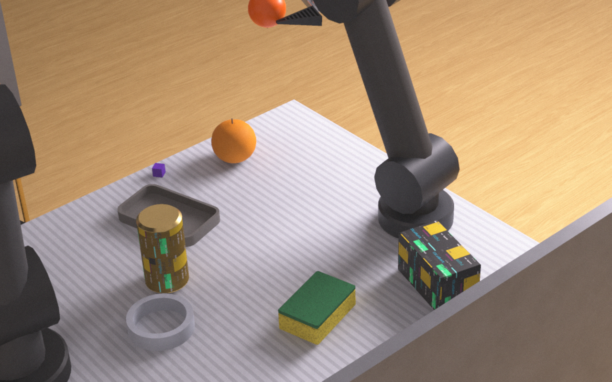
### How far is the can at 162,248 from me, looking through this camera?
1.63 meters

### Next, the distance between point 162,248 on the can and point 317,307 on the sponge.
0.24 meters

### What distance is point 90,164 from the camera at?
3.27 meters

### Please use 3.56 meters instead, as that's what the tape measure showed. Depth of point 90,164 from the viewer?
3.56 meters

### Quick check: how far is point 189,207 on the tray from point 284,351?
0.41 meters

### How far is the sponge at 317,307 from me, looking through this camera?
1.73 meters

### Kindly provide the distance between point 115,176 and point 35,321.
1.95 meters

